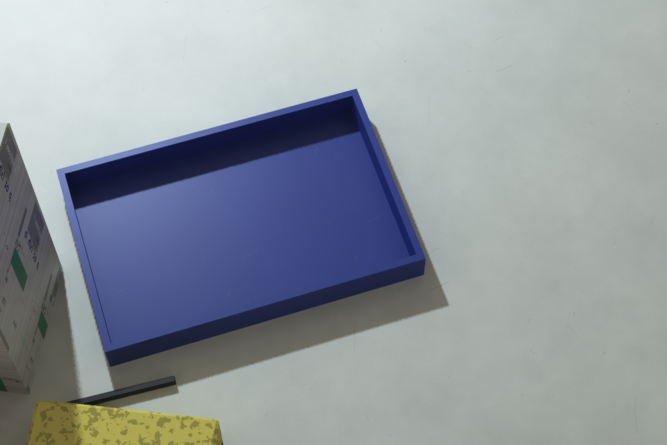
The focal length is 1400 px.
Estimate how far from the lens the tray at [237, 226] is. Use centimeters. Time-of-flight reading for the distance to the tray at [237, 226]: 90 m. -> It looks closer to 90.3 cm, so I'd double-check that 90 m.
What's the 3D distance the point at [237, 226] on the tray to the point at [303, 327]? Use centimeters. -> 8.2 cm
